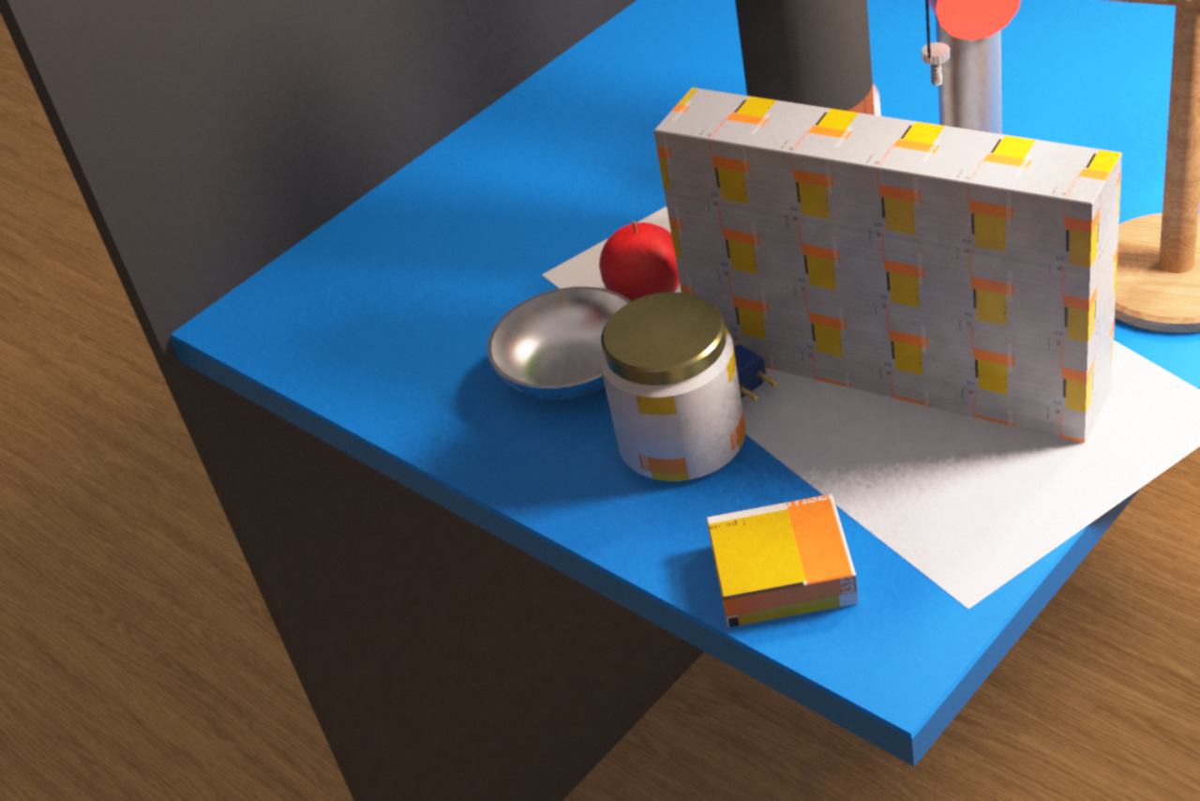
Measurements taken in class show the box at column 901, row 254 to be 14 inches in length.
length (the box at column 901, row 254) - 14 inches
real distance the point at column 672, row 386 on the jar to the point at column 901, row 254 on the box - 8 inches
